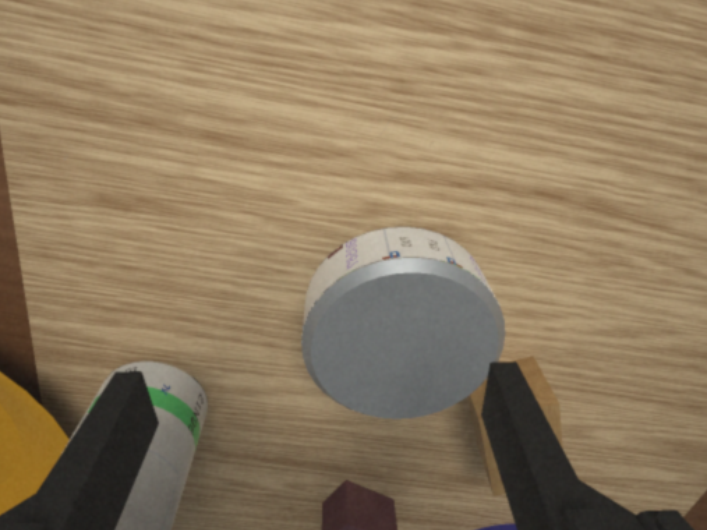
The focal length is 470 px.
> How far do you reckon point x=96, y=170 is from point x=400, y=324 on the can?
136 mm
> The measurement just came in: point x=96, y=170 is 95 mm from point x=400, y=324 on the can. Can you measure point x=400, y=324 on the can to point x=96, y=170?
95 mm
